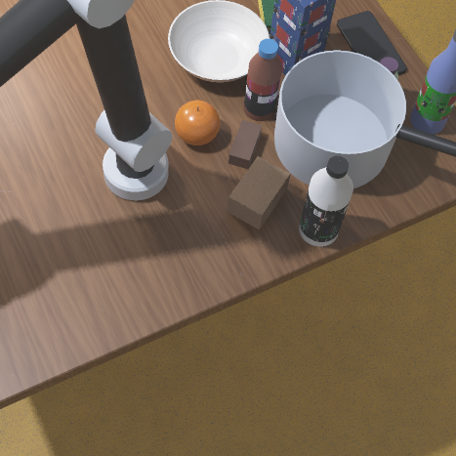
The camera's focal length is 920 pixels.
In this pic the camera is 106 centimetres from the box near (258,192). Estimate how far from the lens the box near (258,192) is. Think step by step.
Distance ≈ 106.0 cm (your figure)
Answer: 106.0 cm
